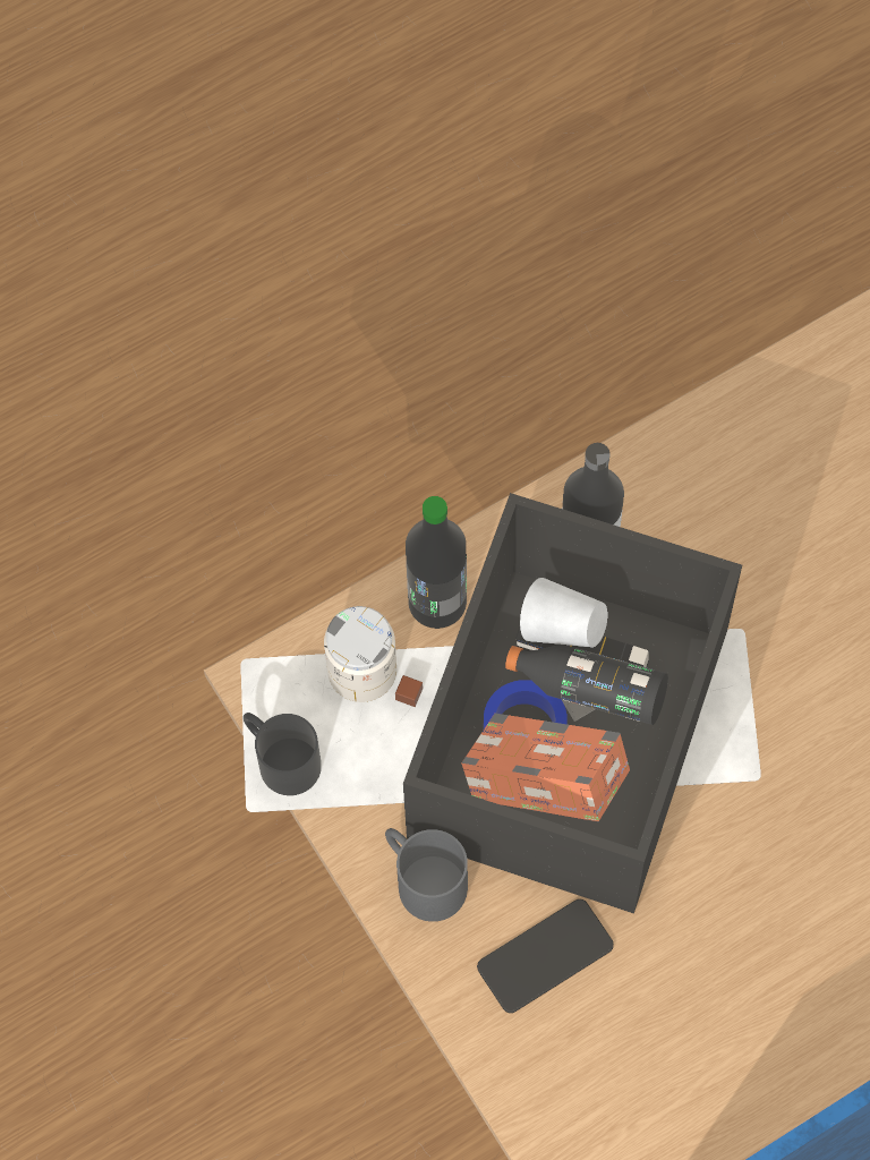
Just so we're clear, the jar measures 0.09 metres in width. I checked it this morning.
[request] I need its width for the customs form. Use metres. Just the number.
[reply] 0.09
